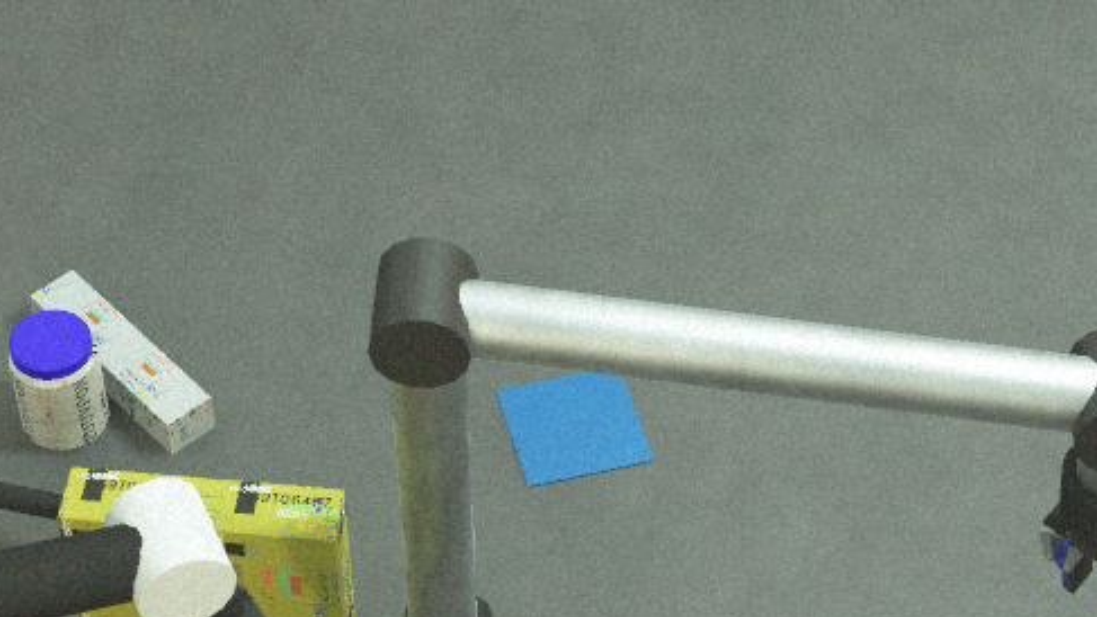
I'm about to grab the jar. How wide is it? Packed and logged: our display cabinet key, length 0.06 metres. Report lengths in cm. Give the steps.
Depth ≈ 240.7 cm
Edge pixels: (14, 388), (100, 371)
Size in pixels = √((100 - 14)² + (388 - 371)²) = 88 px
Focal length ≈ 2930 px
Actual size = depth · size in pixels / focal length = 240.7 · 88 / 2930 = 7.2 cm
